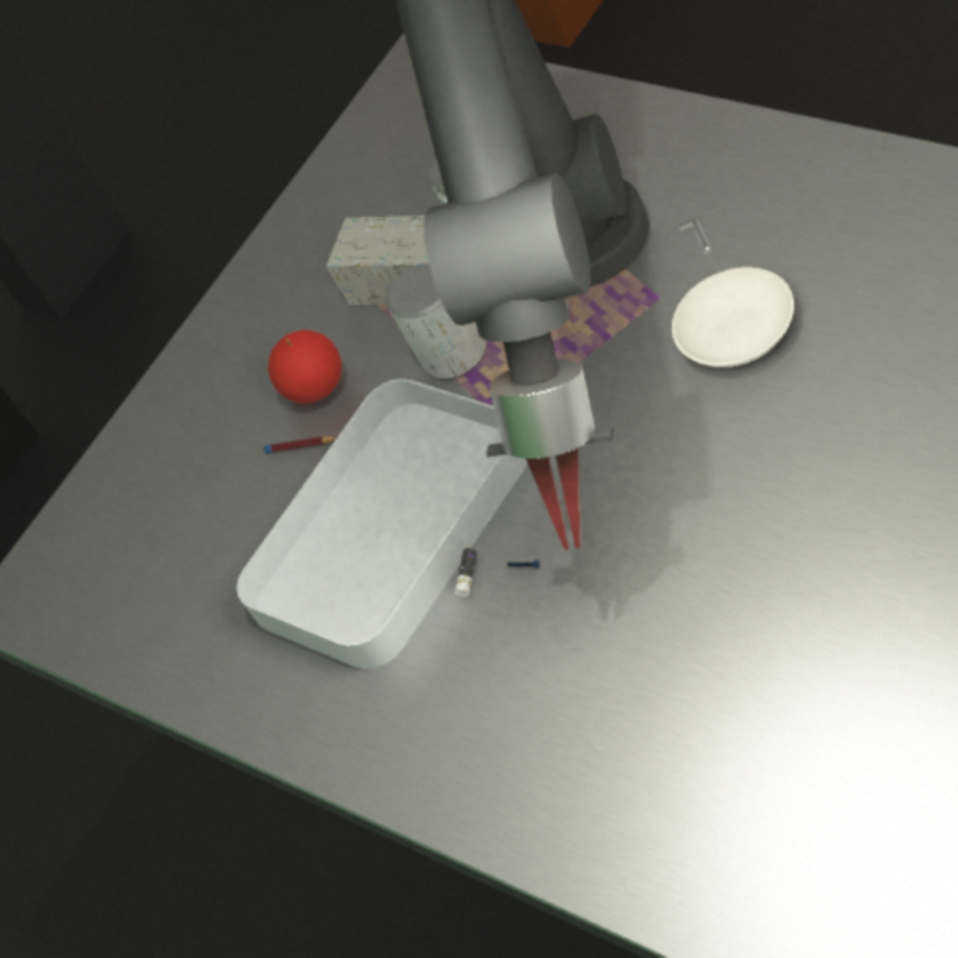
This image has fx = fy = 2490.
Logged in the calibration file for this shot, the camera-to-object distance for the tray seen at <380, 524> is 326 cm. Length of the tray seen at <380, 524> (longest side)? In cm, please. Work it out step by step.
Distance ≈ 326.0 cm (from the question)
Edge pixels: (299, 642), (467, 399)
Size in pixels = √((467 − 299)² + (642 − 399)²) = 295 px
Real size = distance × size in pixels ÷ focal length = 326.0 × 295 ÷ 2490 = 38.6 cm
